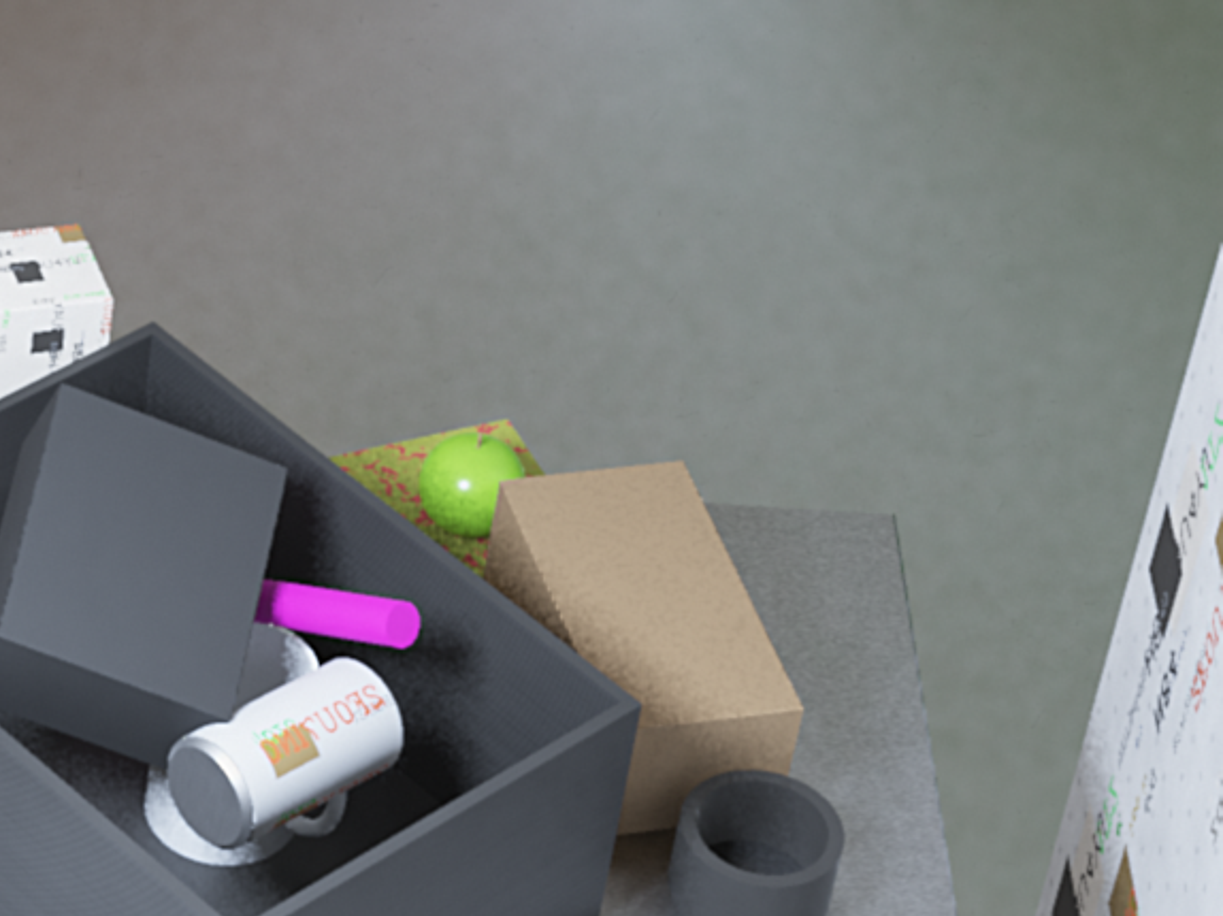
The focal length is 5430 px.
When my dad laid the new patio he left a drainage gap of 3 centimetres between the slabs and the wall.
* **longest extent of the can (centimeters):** 13
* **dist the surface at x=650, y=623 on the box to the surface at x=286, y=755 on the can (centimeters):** 31
